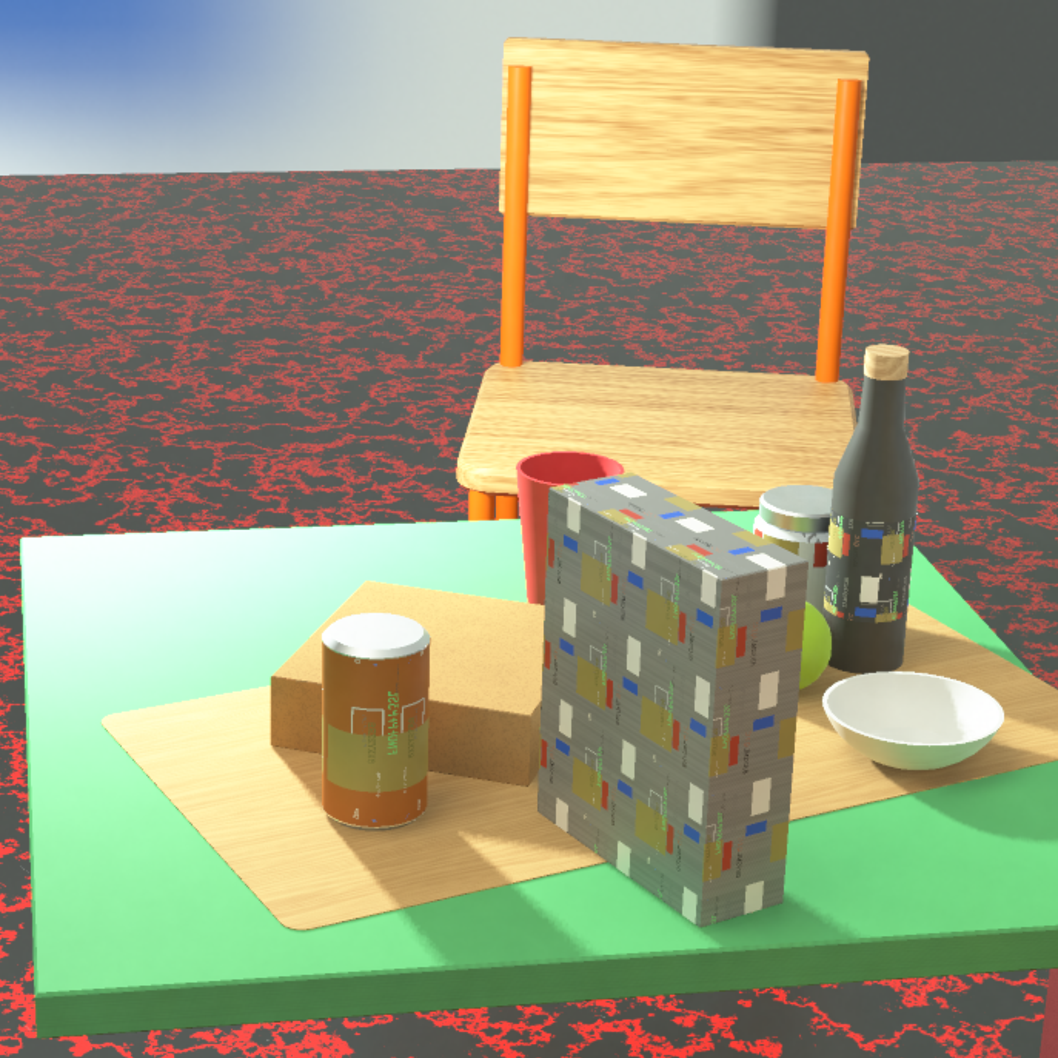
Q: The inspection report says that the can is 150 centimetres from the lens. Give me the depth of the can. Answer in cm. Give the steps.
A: Depth ~ 150.0 cm (as stated)
There's nothing to calculate: the depth is 150.0 cm.
